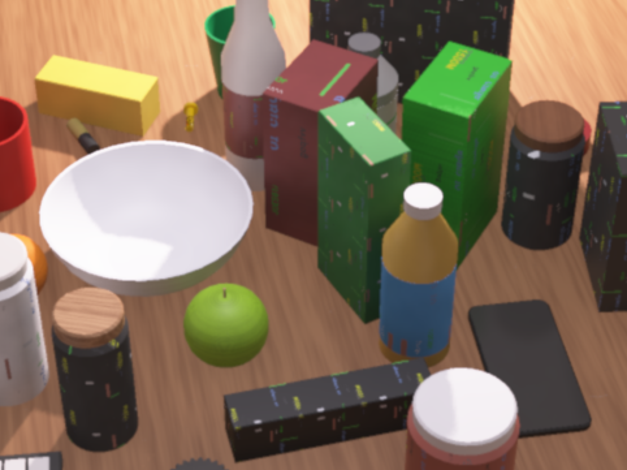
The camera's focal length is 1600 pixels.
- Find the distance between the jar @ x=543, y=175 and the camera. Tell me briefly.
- Approximately 1.42m.
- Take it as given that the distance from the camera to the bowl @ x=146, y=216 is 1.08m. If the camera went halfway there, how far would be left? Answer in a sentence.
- It works out to 0.54m.
